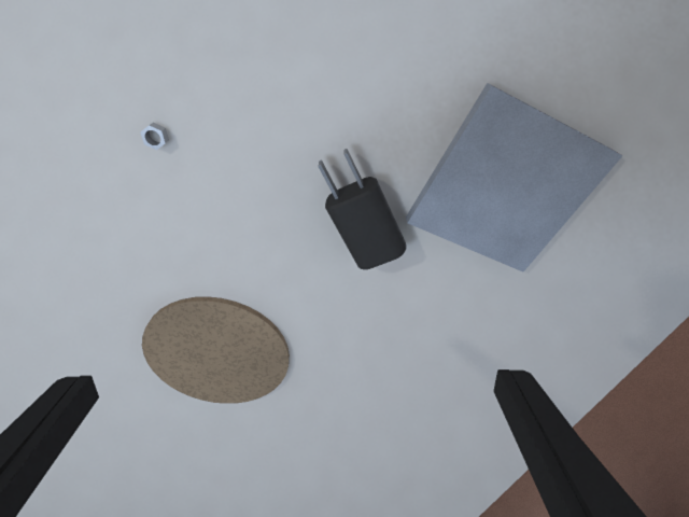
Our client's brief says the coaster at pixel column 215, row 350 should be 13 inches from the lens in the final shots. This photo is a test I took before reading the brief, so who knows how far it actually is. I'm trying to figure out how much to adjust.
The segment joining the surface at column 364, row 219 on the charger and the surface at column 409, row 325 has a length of 3.5 inches.
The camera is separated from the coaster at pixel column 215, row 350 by 10.3 inches.
